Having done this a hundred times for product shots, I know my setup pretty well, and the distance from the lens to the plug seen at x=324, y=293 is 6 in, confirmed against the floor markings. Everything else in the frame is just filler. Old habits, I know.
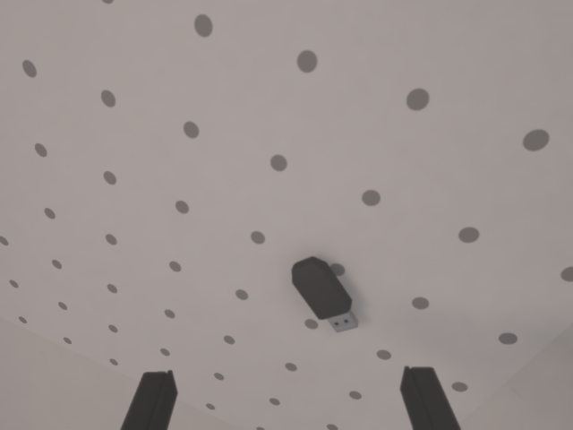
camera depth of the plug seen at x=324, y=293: 6 in.
